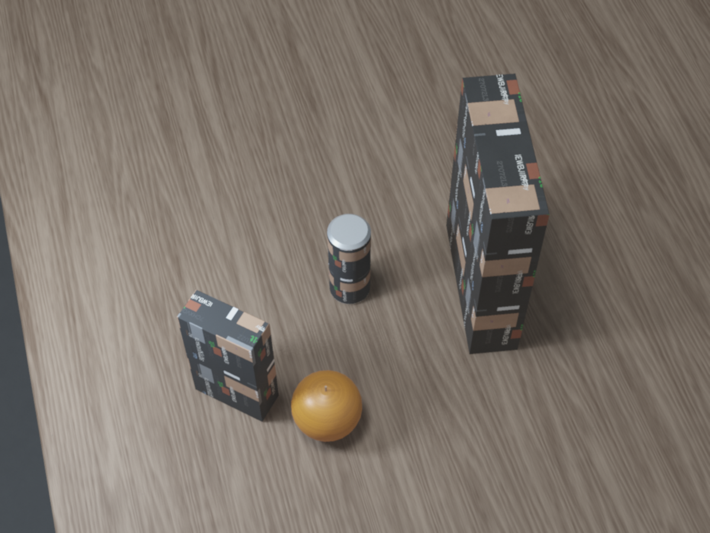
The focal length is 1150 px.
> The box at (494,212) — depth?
1.21 m
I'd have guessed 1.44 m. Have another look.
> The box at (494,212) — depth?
1.21 m
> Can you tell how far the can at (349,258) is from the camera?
1.4 m
